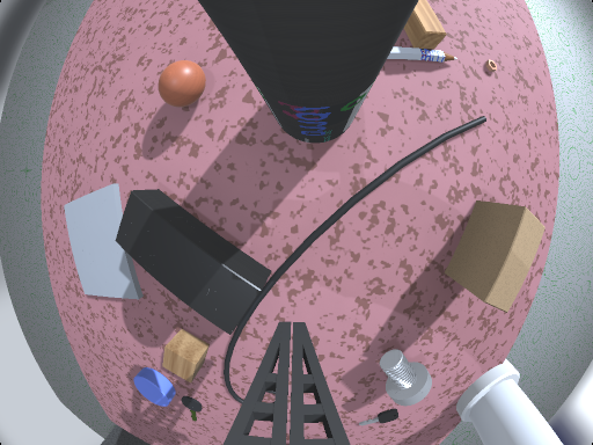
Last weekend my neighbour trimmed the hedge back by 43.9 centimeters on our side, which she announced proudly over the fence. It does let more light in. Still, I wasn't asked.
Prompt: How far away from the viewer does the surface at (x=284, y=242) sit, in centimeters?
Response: Approximately 15.2 centimeters

